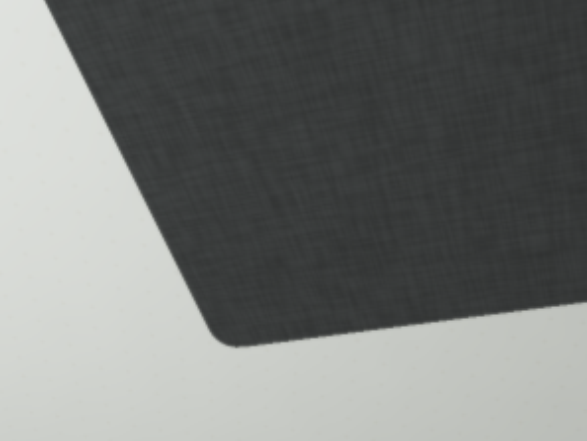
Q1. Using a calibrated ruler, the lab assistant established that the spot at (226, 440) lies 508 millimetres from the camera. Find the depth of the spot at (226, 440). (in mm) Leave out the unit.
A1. 508

